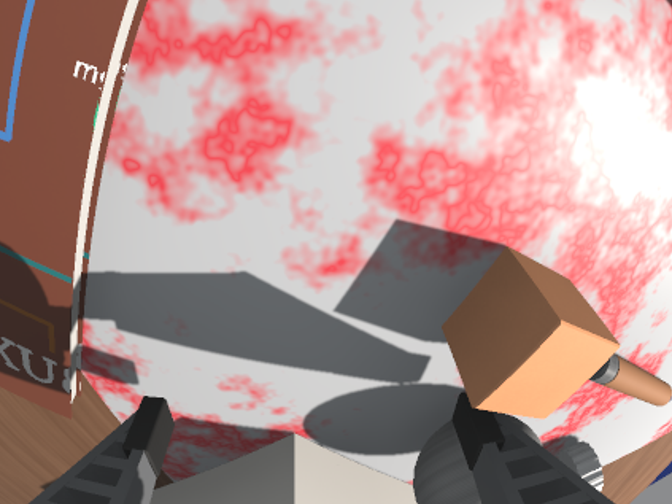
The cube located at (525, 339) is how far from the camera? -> Around 7.3 cm.
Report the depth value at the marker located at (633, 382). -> Around 11.5 cm.
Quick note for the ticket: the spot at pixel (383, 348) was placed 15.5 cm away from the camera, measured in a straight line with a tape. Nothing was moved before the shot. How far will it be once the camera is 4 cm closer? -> 11.5 cm.
